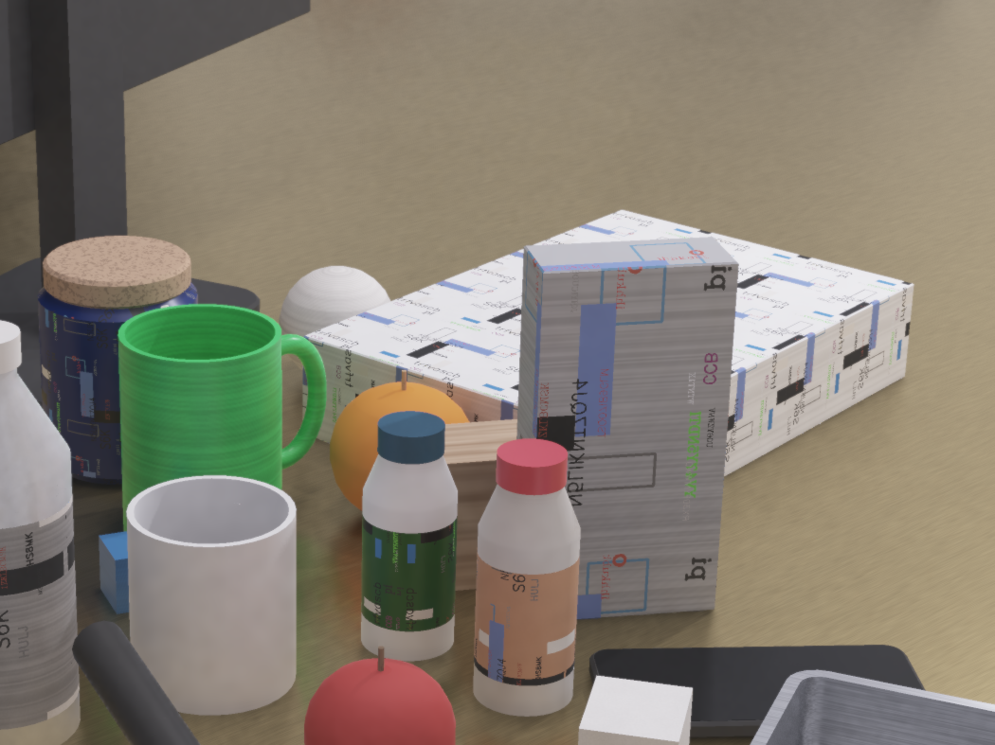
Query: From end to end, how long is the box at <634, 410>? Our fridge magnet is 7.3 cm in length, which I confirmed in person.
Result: Somewhere around 17.8 cm.
